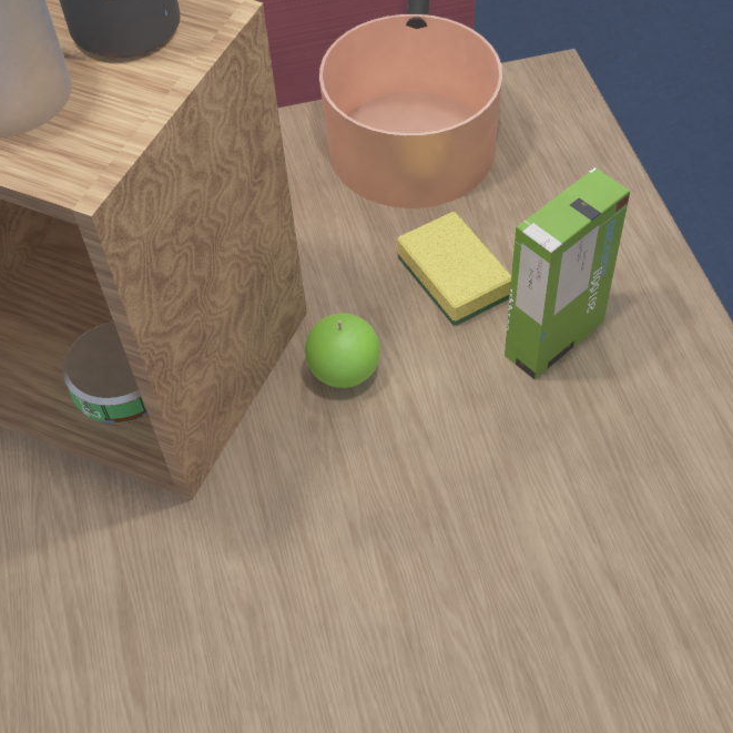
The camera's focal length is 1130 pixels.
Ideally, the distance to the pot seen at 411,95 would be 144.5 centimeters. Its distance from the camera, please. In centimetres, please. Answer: It's 117.1 centimeters away.
